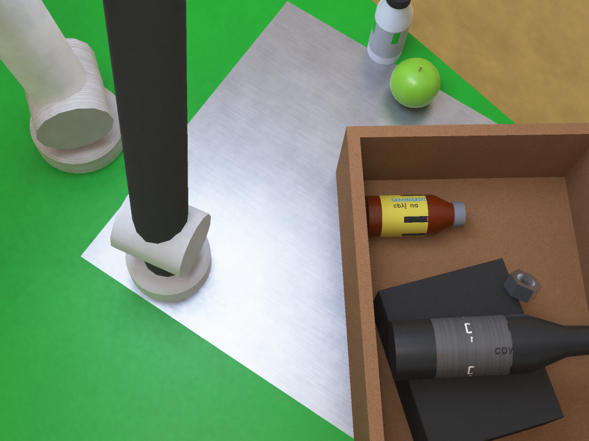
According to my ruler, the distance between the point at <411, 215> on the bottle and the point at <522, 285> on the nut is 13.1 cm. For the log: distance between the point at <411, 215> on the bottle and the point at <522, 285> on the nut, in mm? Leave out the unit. 131
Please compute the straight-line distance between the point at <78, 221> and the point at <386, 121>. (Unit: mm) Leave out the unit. 347
